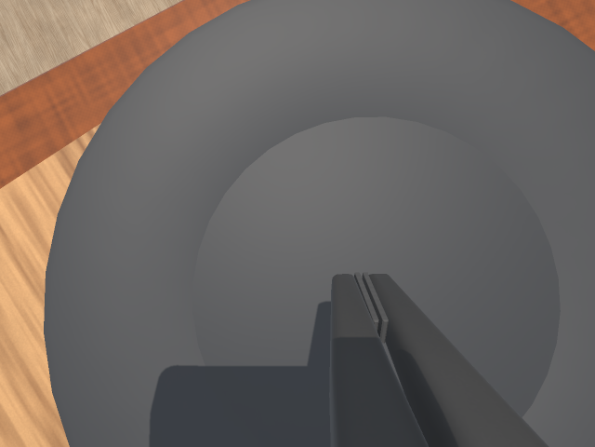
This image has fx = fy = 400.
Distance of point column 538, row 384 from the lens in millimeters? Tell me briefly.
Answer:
It's roughly 172 mm from the lens.
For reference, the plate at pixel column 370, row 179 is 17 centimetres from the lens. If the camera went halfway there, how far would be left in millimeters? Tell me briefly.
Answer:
It works out to 85 mm.
